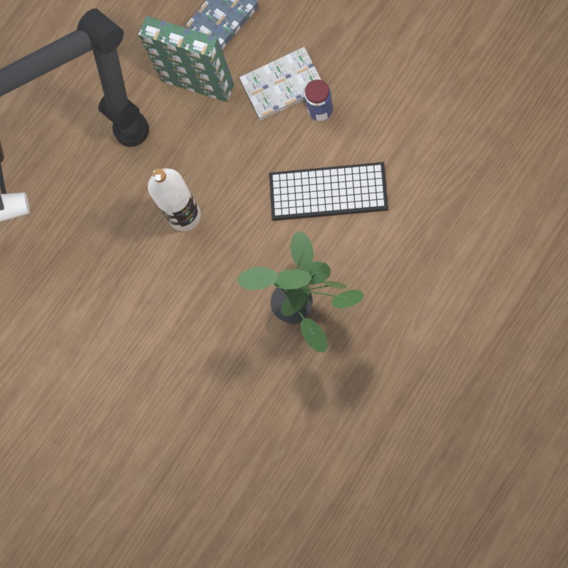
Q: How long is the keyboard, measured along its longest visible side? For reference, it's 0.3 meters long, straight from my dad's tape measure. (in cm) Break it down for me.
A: True size ≈ 30.0 cm (your figure)
So the length is 30.0 cm.
